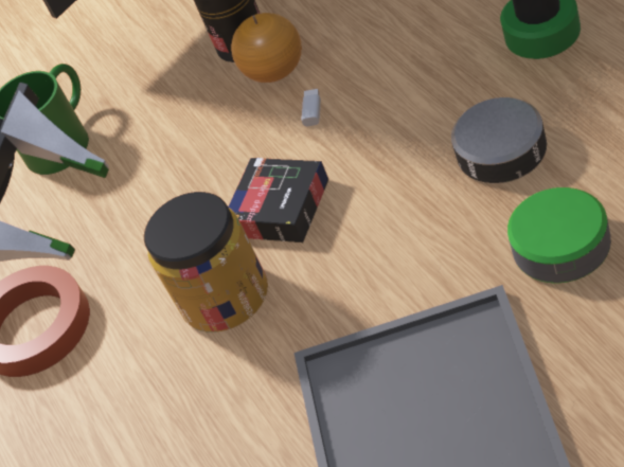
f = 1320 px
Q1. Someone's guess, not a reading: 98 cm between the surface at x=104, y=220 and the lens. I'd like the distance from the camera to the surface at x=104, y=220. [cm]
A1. 133.4 centimetres

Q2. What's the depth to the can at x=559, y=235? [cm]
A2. 111 centimetres

